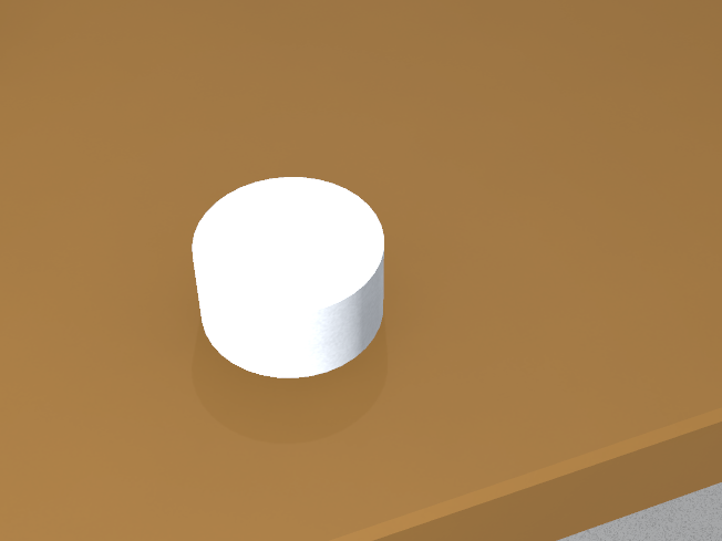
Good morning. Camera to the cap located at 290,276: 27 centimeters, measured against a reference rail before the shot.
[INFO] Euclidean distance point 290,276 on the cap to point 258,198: 2.5 centimeters
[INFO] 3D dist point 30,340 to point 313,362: 6.6 centimeters
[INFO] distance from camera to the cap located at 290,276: 27 centimeters
